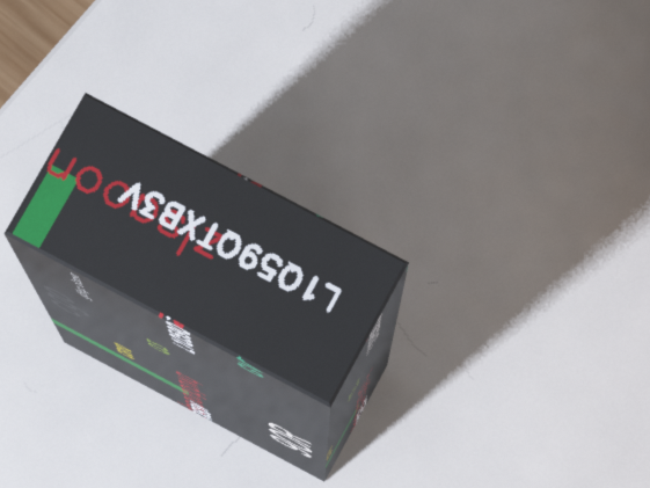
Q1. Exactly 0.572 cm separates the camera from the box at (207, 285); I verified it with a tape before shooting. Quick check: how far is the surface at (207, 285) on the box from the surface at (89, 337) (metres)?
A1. 0.114 m

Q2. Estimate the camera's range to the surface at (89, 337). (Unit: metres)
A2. 0.678 m

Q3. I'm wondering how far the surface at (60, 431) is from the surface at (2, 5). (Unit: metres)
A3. 0.941 m

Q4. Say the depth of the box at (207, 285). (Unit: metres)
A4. About 0.572 m, going by the photo. Is 0.572 cm a typo?

